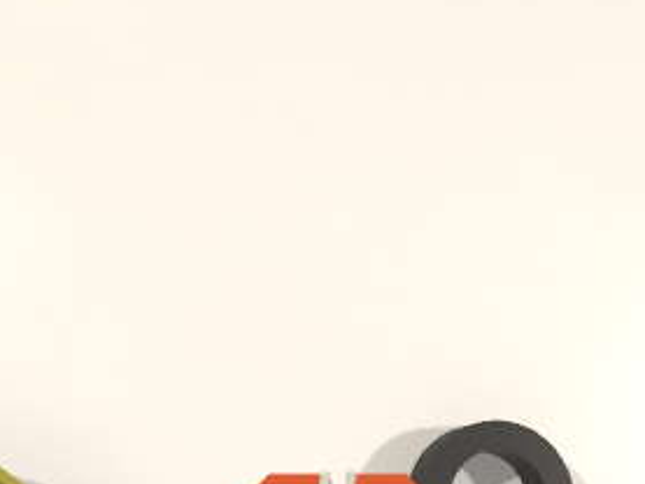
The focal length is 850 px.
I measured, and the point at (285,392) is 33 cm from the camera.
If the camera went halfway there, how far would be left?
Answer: 16.5 cm
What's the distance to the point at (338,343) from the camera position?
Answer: 33.8 cm
